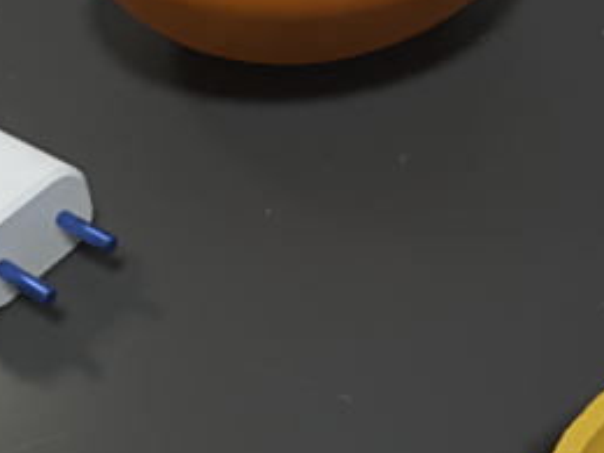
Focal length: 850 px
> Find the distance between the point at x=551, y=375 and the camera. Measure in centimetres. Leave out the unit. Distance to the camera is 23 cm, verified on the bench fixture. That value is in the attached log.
23
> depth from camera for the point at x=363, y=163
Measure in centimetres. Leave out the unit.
29.6
